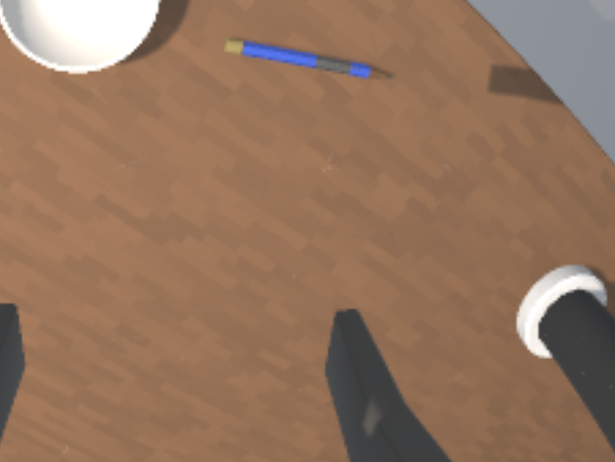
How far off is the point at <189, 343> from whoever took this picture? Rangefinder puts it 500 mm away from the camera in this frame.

500 mm

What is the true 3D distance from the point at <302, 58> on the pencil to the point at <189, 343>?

approximately 244 mm

